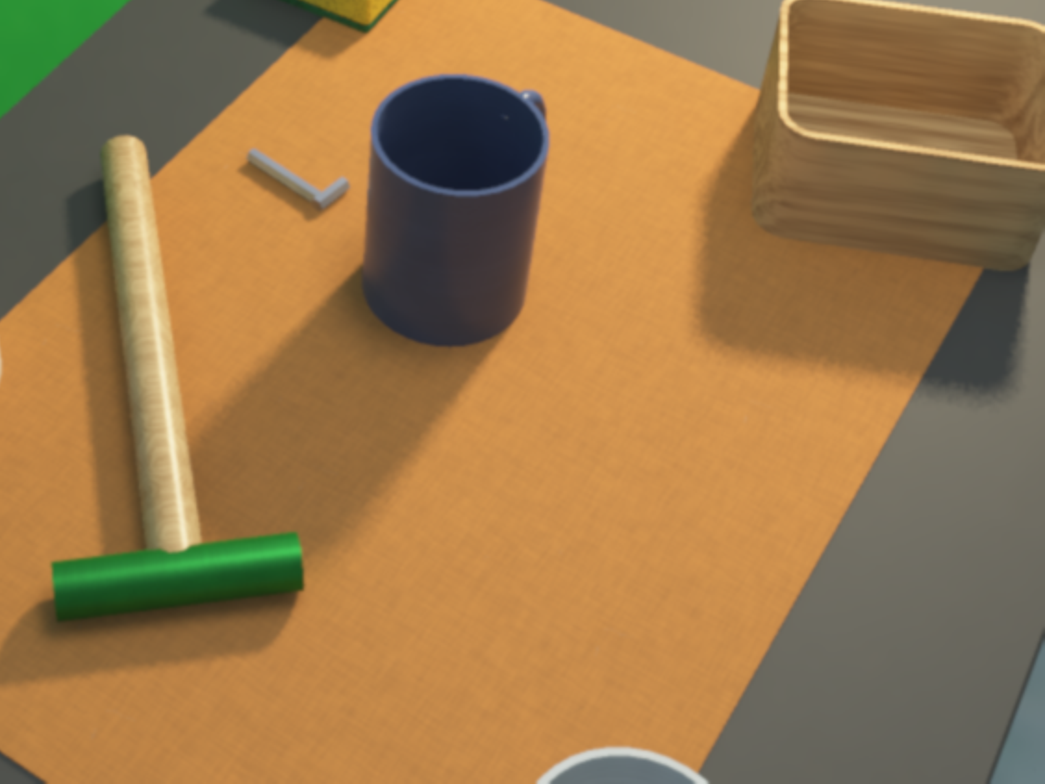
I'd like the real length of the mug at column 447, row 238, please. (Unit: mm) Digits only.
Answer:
137
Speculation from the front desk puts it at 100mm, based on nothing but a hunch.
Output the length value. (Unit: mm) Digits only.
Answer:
137
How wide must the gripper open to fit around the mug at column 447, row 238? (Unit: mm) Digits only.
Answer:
83
